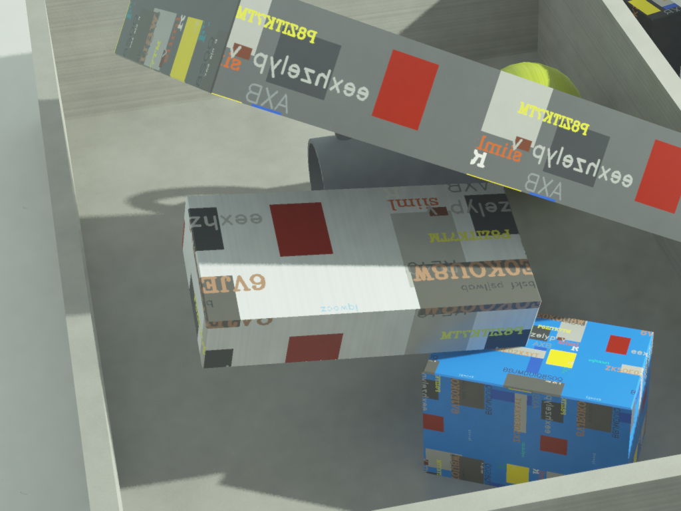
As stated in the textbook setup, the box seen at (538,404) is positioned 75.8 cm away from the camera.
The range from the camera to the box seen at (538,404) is 75.8 cm.
